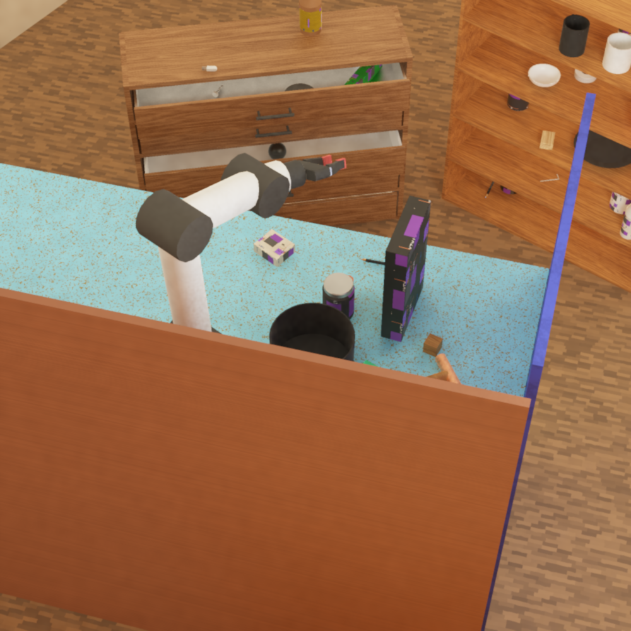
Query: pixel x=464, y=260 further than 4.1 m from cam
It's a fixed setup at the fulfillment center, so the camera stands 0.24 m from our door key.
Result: No
